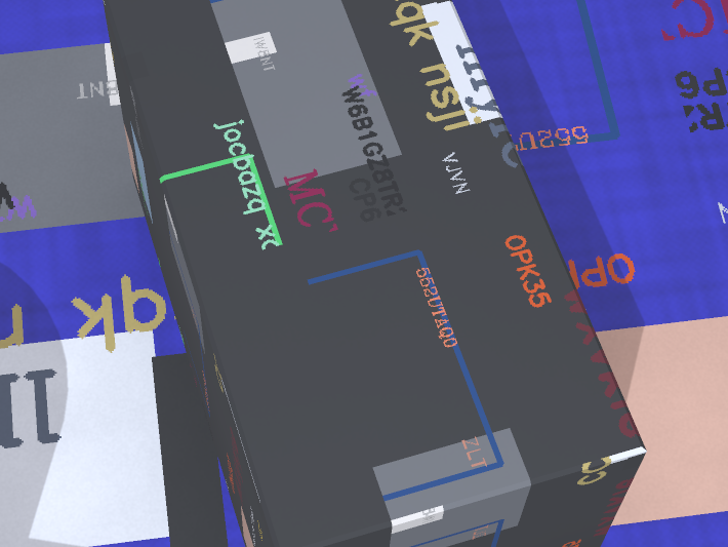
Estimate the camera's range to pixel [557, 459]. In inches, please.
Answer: 11.4 inches
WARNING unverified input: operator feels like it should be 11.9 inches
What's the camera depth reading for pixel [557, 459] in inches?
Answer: 11.4 inches
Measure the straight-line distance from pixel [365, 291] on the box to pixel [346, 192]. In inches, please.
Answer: 0.8 inches
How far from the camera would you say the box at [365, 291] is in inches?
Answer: 12 inches
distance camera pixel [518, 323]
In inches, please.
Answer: 11.9 inches
